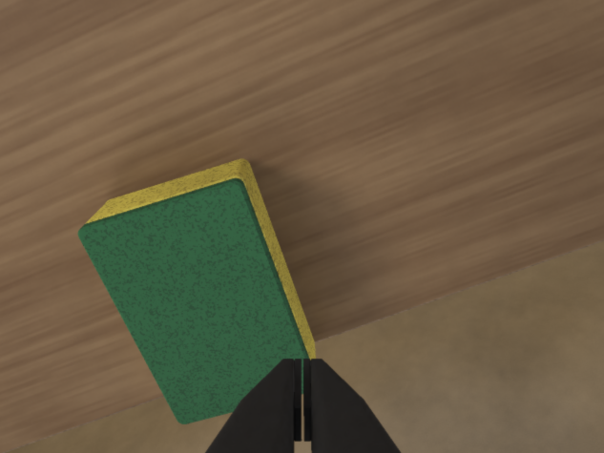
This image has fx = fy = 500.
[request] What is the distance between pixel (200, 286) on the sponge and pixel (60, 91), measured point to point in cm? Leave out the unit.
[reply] 10
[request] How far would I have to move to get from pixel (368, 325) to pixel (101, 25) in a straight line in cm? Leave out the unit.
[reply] 44.9
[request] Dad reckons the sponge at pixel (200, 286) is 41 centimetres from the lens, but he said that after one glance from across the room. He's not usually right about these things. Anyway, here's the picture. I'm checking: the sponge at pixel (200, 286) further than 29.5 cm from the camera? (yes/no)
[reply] no
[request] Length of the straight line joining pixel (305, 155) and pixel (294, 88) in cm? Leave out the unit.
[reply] 2.9
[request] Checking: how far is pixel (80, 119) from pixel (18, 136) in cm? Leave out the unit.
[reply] 2.9
